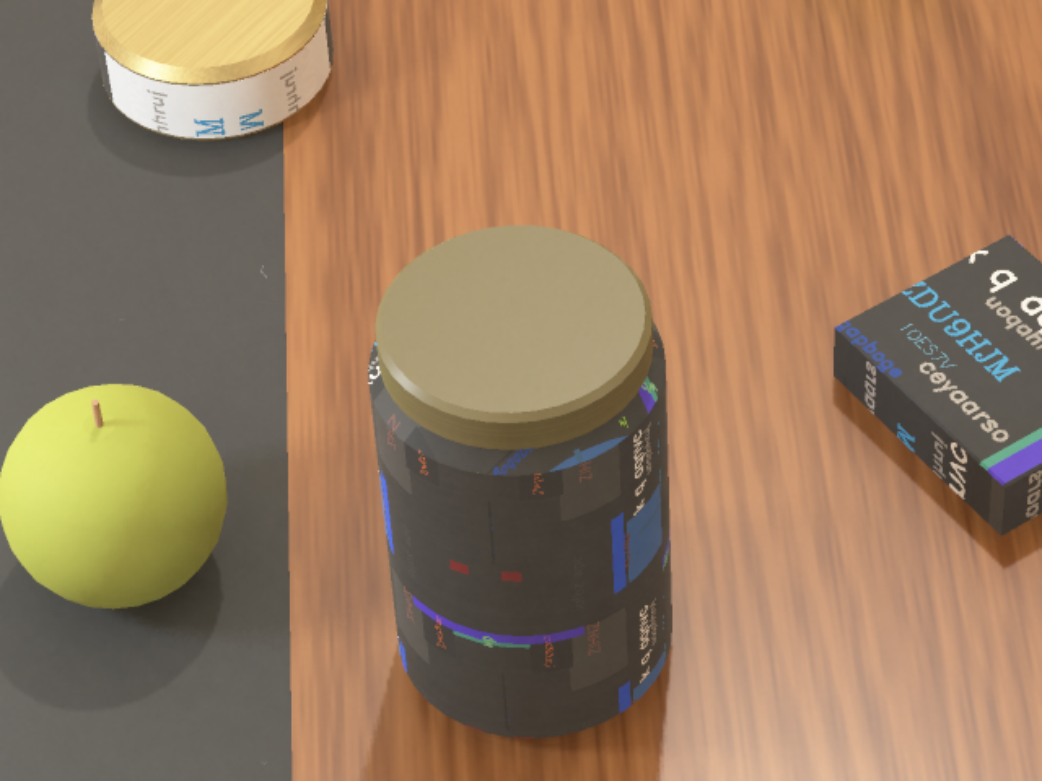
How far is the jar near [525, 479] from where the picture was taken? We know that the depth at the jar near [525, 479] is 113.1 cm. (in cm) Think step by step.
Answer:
Distance from the camera = 113.1 cm (from the question)
So the depth is 113.1 cm.
